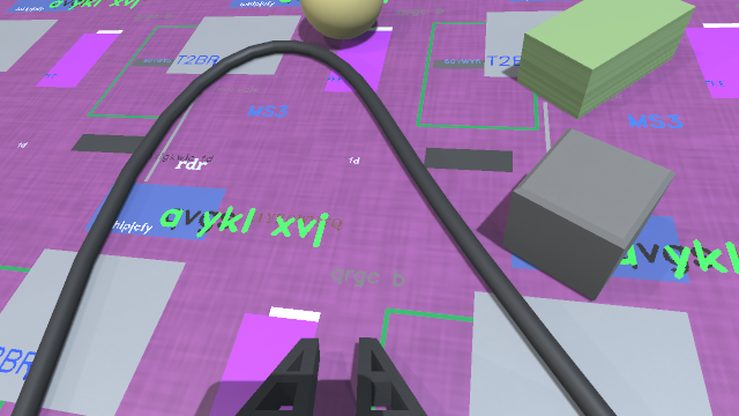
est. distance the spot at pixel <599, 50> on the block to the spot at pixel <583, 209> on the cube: 81 millimetres.
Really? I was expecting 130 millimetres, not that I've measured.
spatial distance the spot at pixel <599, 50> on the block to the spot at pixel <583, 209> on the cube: 81 millimetres.
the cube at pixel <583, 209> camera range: 118 millimetres.
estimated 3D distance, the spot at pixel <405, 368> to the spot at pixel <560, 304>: 49 millimetres.
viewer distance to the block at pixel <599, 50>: 167 millimetres.
